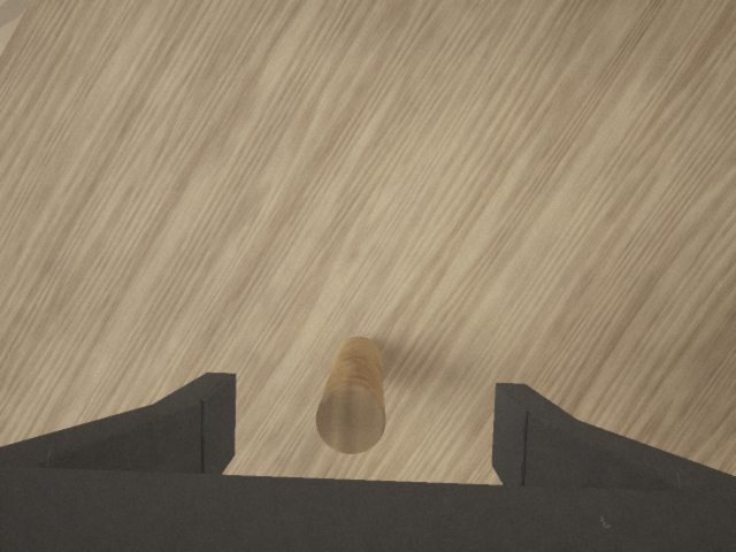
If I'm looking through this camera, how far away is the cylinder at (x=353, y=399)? 122 mm
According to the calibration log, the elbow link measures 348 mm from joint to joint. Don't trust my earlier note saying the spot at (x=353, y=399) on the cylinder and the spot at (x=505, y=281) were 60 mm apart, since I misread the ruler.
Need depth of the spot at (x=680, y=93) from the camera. 186 mm
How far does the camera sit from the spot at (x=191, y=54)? 188 mm
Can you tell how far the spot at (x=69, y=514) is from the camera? 26 mm
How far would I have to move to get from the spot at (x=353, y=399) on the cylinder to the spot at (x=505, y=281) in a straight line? 107 mm
